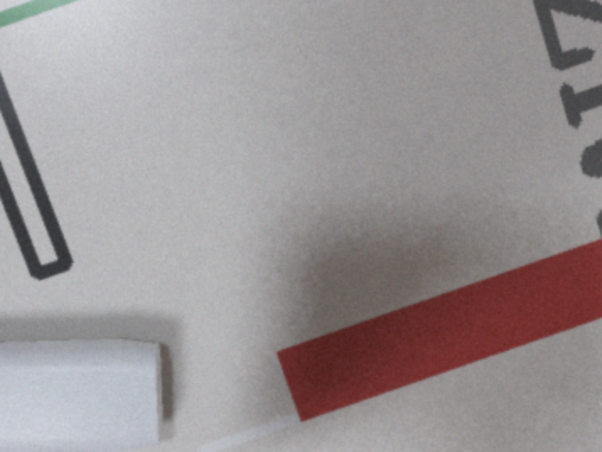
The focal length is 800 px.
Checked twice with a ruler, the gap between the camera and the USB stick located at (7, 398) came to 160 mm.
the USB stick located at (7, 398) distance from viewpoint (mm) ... 160
